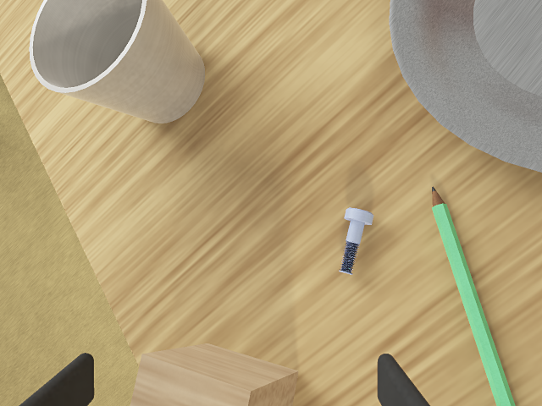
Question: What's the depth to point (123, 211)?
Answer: Around 0.313 meters

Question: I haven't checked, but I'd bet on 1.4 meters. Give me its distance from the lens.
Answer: Around 0.313 meters

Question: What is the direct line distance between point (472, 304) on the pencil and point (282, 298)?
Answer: Around 0.101 meters

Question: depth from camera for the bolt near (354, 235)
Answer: Around 0.23 meters

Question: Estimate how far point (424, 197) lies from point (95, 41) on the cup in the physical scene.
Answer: Around 0.242 meters

